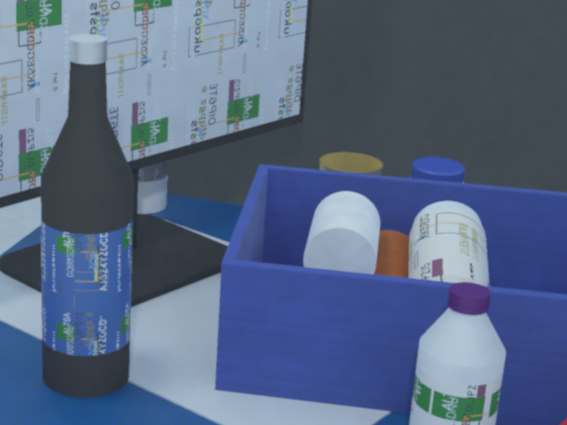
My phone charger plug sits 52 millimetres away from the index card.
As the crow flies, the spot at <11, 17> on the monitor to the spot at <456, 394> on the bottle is 510 millimetres.
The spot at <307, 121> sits 1646 millimetres from the camera.
